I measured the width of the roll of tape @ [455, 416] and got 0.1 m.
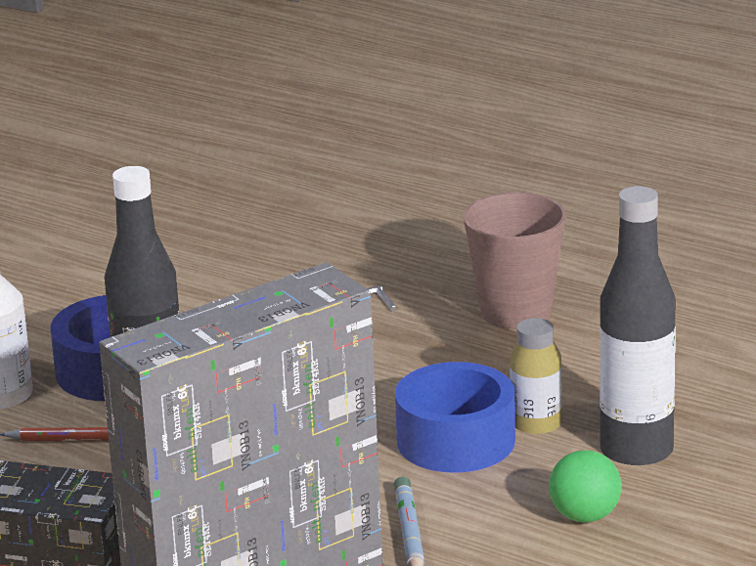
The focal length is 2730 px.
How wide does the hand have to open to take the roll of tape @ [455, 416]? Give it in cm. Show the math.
Actual size ≈ 10.0 cm, as given
Answer: 10.0 cm
